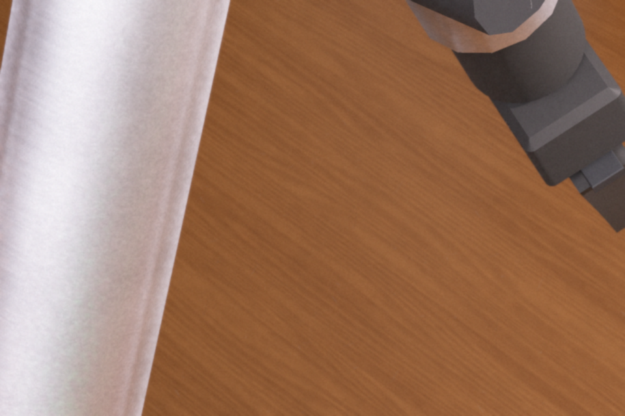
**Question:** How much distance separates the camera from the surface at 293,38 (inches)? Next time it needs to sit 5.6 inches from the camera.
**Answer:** 107.8

